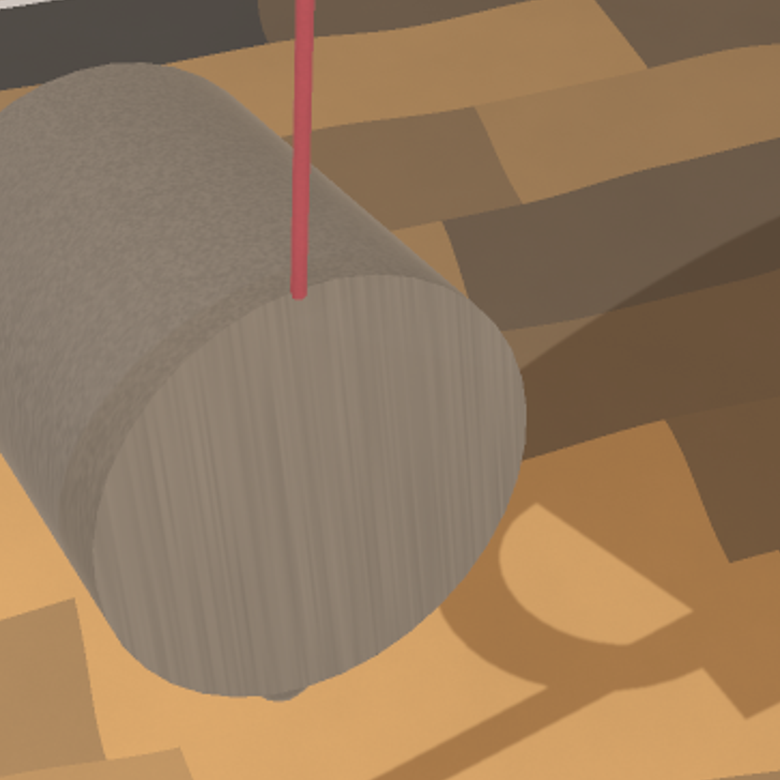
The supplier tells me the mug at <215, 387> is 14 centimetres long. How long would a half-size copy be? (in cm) 7 centimetres
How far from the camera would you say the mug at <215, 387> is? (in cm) around 33 centimetres
